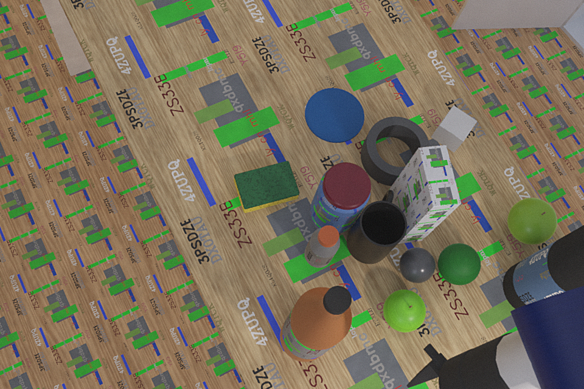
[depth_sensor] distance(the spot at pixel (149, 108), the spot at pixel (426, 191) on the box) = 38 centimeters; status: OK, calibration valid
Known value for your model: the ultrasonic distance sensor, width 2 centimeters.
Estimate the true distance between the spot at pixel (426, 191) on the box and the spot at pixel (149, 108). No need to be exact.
I get 38 centimeters.

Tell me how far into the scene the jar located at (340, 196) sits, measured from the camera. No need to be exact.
It's 74 centimeters away.

